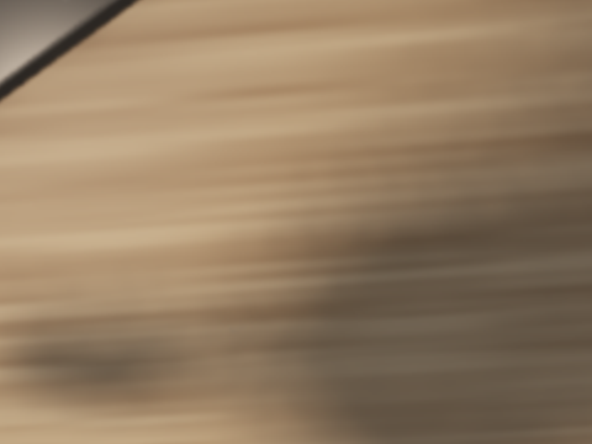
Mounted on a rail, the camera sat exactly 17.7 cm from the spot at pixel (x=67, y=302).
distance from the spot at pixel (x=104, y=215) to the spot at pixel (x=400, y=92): 7.3 cm
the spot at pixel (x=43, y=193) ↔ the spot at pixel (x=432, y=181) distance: 9 cm
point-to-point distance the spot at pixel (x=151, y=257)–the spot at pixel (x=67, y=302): 2.4 cm
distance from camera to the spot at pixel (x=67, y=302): 17.7 cm
